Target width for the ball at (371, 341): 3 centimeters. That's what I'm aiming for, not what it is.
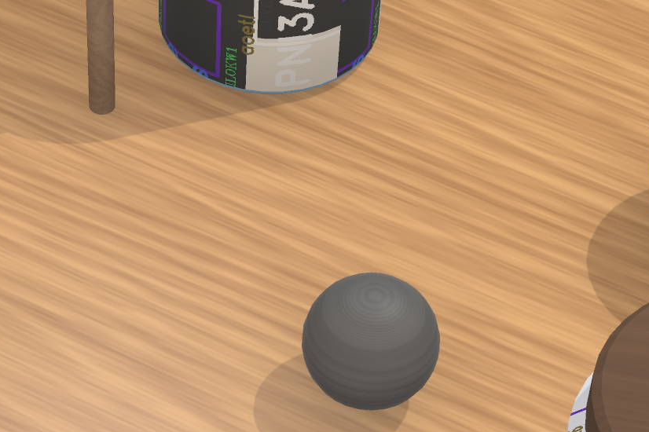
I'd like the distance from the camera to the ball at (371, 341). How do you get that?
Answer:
Real span ≈ 3.9 cm
Edges: (304, 358), (437, 324)
Span in the image = √((437 - 304)² + (358 - 324)²) = 137 px
Focal length ≈ 2450 px
Distance = focal length · real span / span in the image = 2450 · 3.9 / 137 = 69.7 cm
